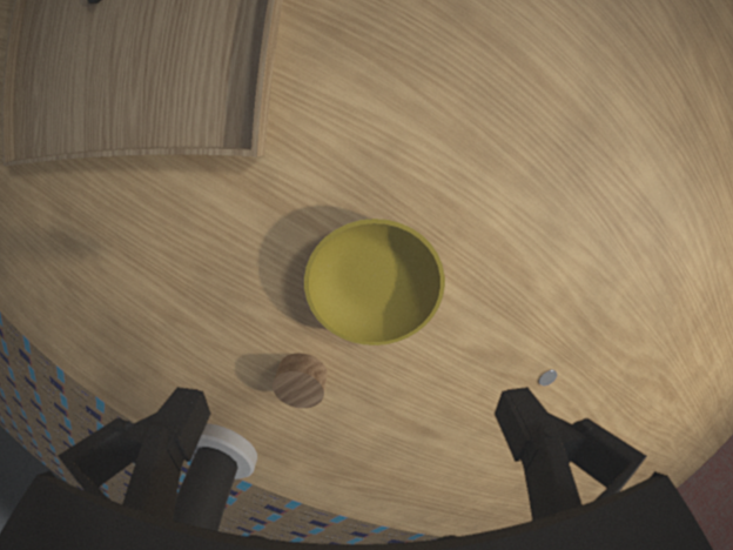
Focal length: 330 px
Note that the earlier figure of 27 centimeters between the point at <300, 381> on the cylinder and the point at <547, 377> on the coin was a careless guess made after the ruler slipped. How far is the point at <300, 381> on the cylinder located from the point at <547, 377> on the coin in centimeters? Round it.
The vector from the point at <300, 381> on the cylinder to the point at <547, 377> on the coin has a length of 23 centimeters.
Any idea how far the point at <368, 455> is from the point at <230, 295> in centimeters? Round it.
Measured point to point, the point at <368, 455> and the point at <230, 295> are 23 centimeters apart.
